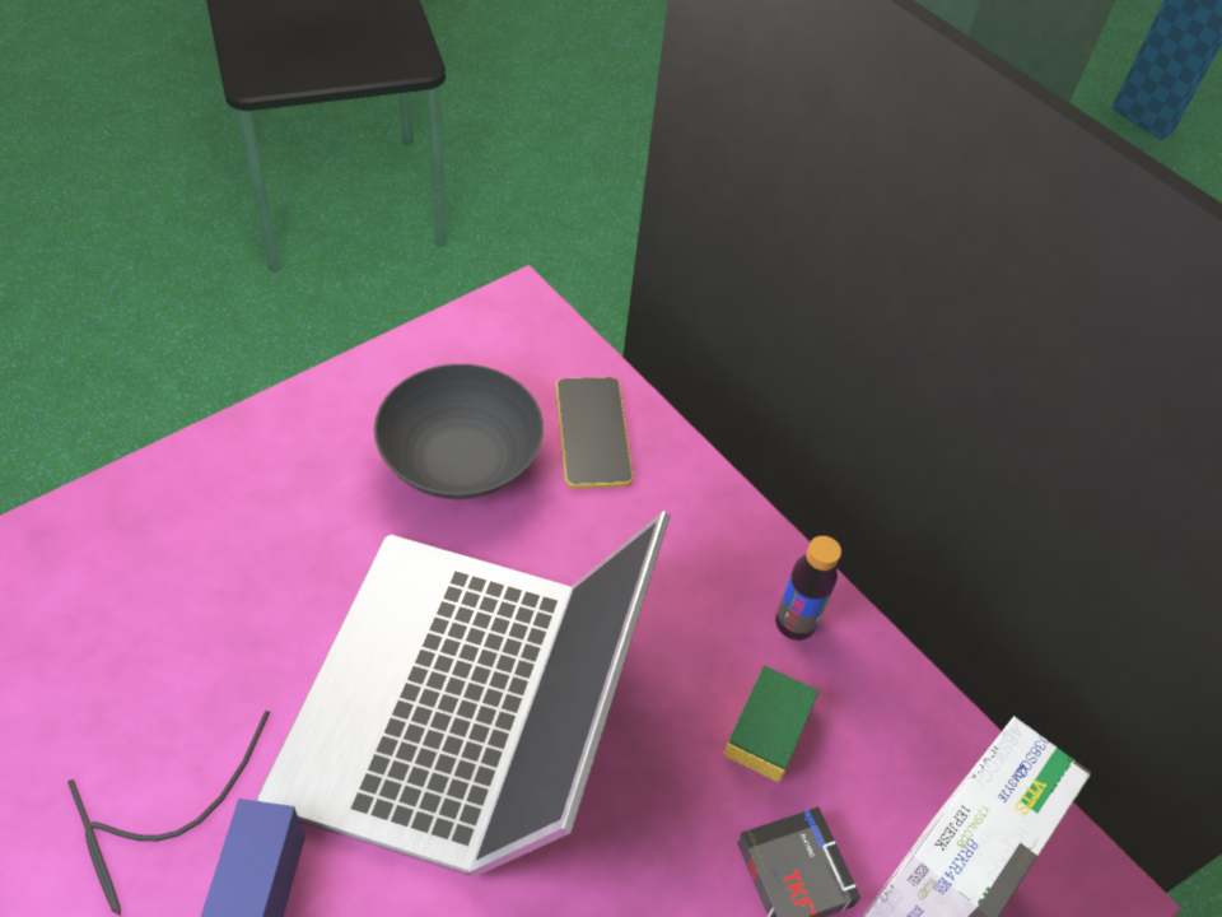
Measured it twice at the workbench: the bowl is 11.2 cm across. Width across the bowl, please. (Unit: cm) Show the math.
Actual size = 11.2 cm, as given
Answer: 11.2 cm
